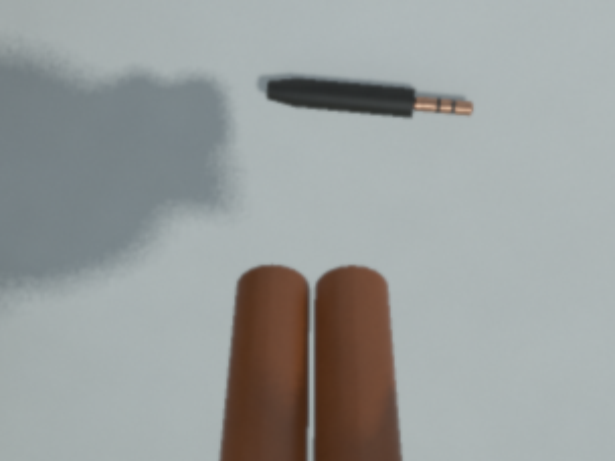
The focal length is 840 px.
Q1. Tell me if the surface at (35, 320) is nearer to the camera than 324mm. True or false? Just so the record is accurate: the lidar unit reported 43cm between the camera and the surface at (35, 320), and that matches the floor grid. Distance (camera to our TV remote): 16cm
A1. False

